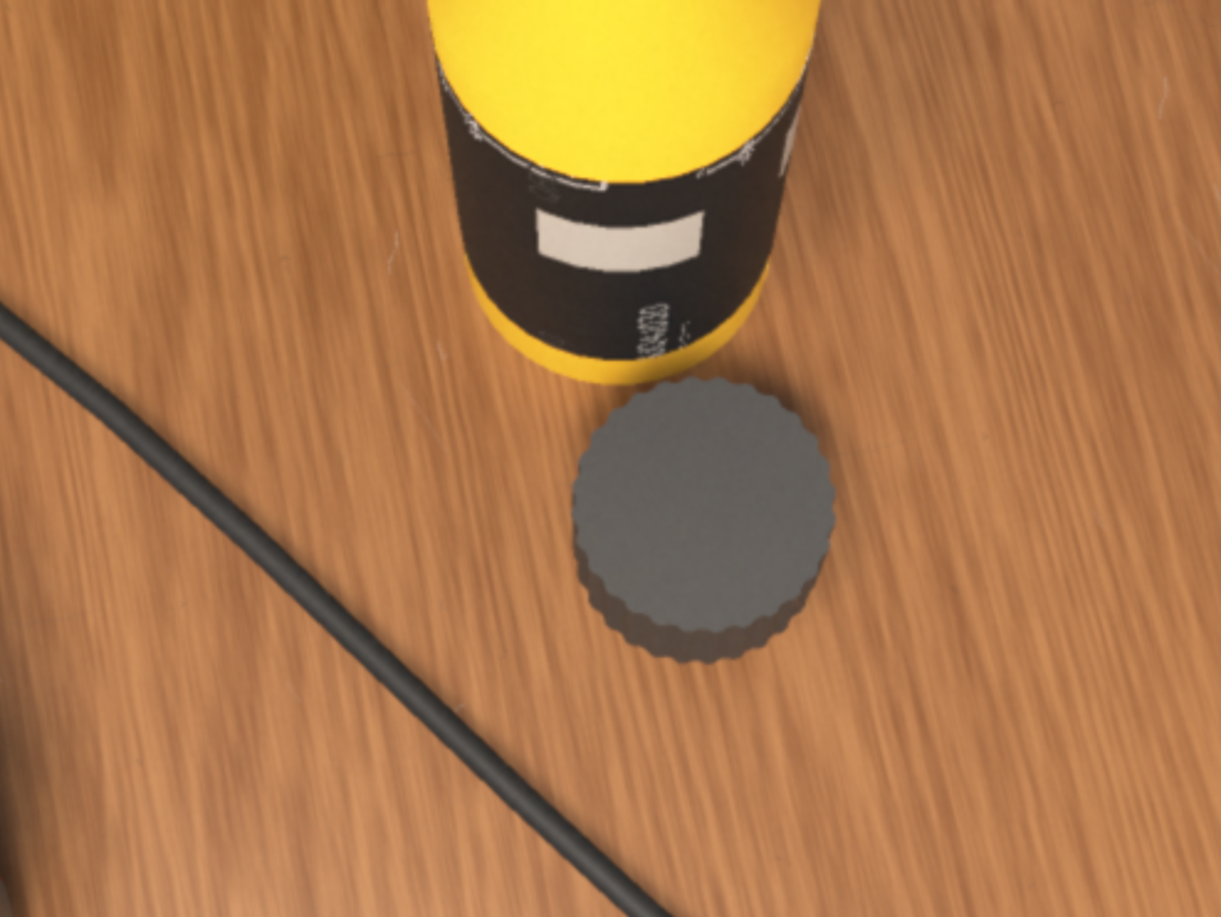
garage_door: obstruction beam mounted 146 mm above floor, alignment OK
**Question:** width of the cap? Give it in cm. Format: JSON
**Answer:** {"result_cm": 4.9}

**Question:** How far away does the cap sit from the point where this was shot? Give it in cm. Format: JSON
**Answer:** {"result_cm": 44.4}

